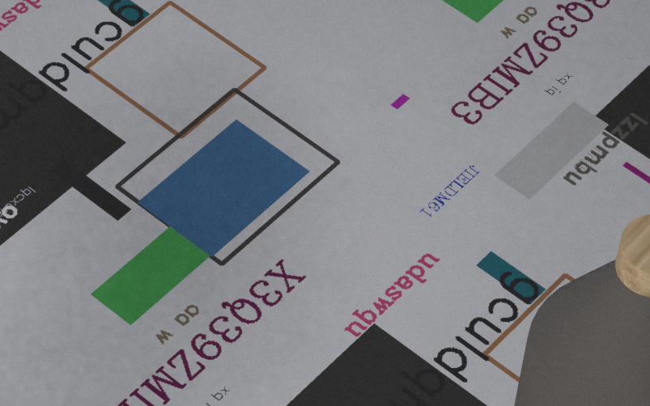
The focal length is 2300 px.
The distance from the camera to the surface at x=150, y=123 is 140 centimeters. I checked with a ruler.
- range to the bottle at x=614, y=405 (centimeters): 98
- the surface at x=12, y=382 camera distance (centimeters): 128
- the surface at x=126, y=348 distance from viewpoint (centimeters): 130
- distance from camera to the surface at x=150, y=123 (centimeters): 140
